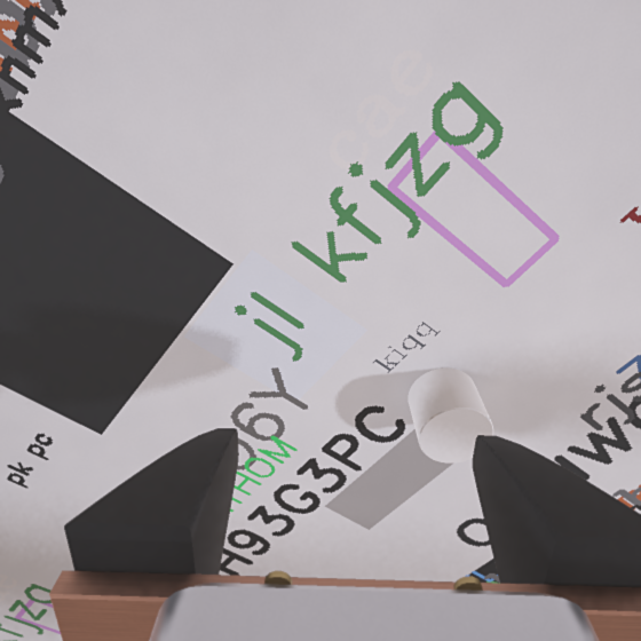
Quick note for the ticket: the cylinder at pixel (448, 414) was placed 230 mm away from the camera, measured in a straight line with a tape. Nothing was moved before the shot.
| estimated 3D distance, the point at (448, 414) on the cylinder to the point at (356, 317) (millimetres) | 61 |
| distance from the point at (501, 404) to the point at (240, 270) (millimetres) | 152 |
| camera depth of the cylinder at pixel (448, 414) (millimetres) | 230 |
